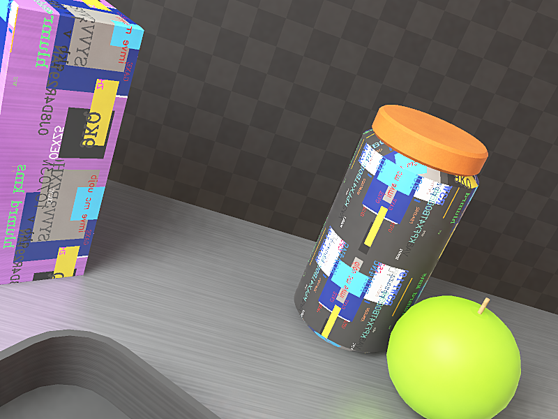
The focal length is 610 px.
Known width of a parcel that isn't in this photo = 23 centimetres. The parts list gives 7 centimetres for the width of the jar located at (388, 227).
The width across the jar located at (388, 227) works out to 7 centimetres.
